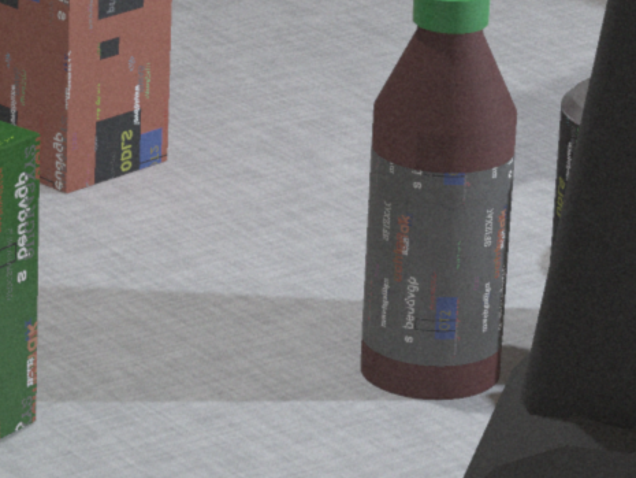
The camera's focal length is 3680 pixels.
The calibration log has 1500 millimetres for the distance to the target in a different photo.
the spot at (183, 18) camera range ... 1886 millimetres
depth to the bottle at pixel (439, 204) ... 1436 millimetres
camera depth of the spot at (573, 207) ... 1089 millimetres
